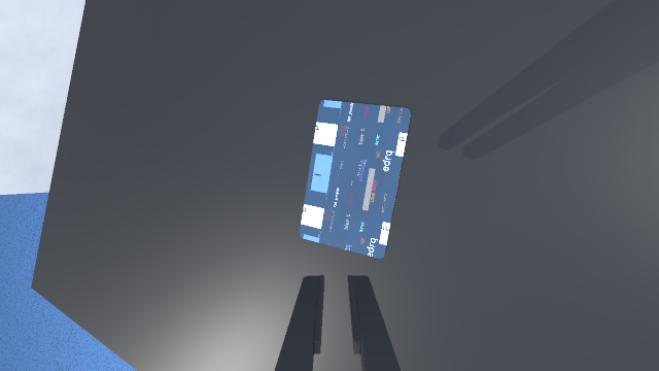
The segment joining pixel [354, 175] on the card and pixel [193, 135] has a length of 12 cm.
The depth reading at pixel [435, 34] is 15 cm.
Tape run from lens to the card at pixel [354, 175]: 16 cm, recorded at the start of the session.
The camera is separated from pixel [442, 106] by 14 cm.
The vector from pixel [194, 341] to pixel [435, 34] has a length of 25 cm.
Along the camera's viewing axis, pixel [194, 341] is 20 cm out.
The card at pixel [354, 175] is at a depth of 16 cm.
